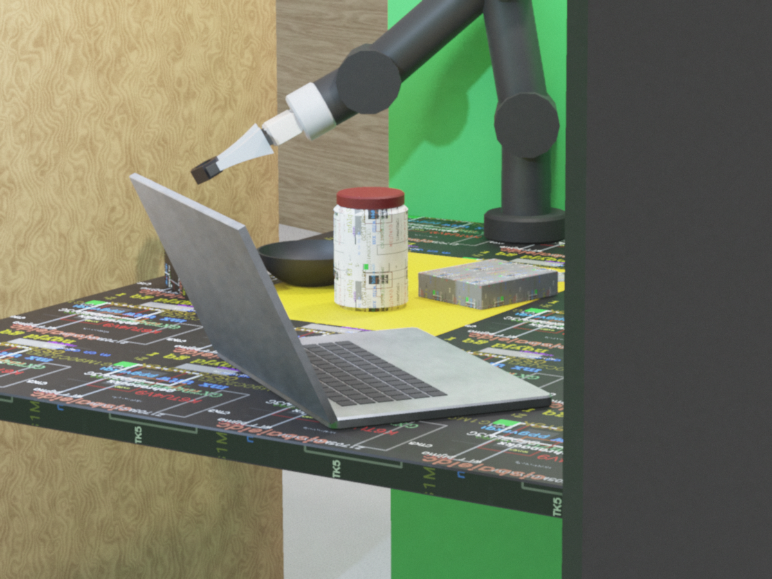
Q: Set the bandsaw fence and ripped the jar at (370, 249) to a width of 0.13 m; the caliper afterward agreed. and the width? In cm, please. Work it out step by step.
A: Actual size ≈ 13.0 cm, as given
No estimate is needed, so the answer is 13.0 cm.
